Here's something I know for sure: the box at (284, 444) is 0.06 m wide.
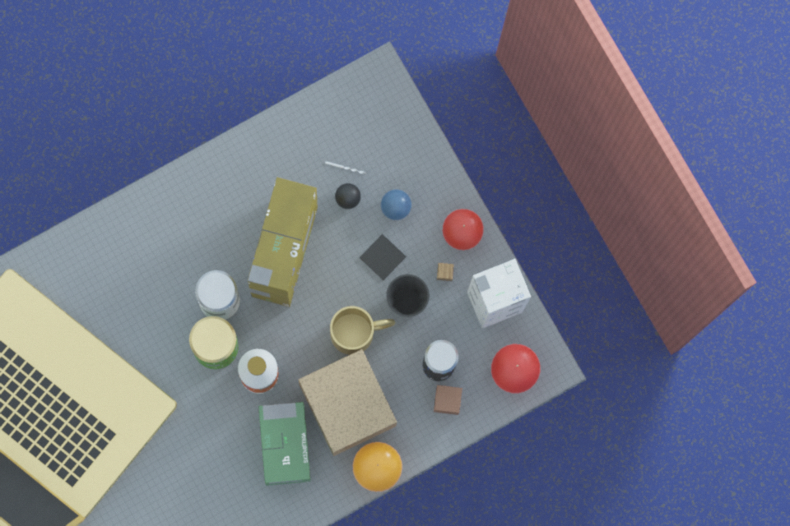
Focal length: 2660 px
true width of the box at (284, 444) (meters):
0.06
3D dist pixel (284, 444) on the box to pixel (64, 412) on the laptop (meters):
0.3
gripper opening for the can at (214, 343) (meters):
0.06
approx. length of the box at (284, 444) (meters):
0.11
